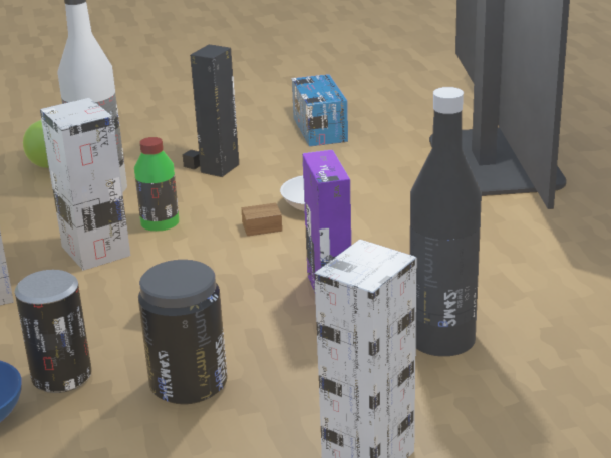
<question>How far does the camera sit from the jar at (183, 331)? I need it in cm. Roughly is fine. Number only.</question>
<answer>114</answer>
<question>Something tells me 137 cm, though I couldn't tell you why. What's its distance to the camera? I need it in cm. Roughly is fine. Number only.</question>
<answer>114</answer>
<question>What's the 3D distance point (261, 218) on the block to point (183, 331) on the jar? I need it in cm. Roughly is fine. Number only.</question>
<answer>39</answer>
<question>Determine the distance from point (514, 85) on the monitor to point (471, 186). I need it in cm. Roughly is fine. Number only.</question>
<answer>40</answer>
